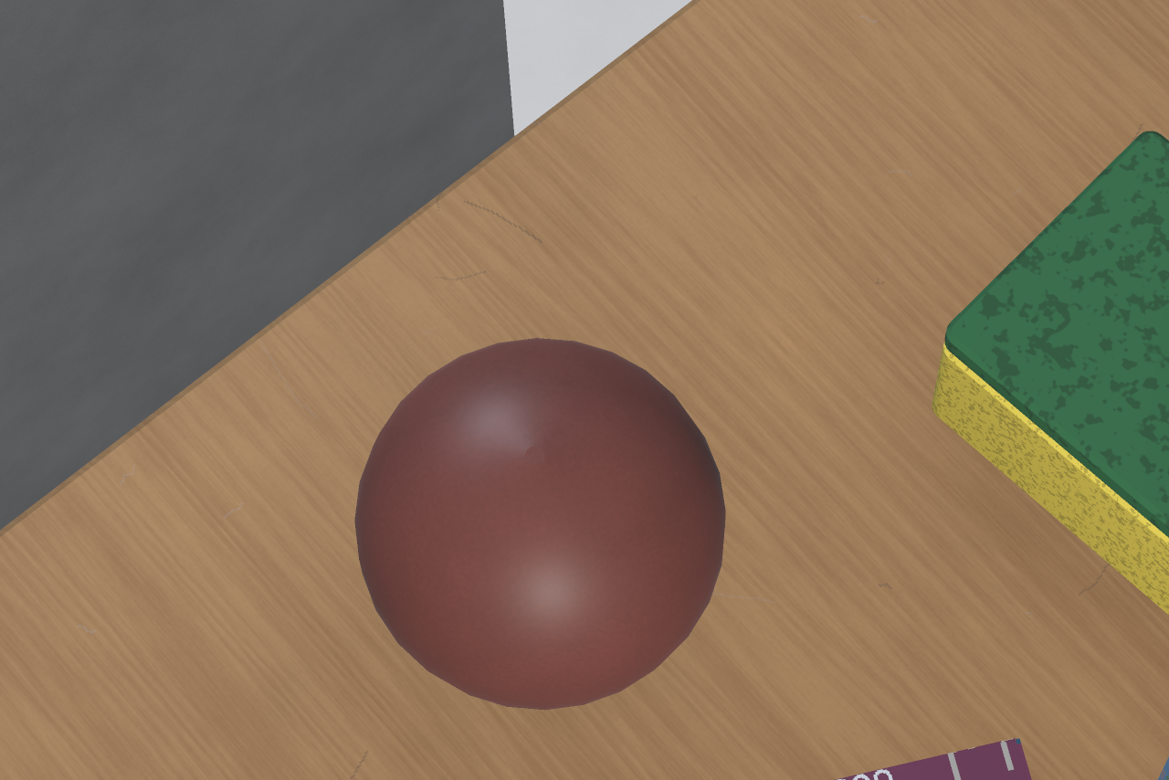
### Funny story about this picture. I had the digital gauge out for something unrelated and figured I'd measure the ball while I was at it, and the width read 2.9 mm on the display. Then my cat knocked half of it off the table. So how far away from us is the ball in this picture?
Close to 591 mm.

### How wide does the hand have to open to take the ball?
That 2.9 mm doesn't fit this picture. I'd estimate 65 mm.

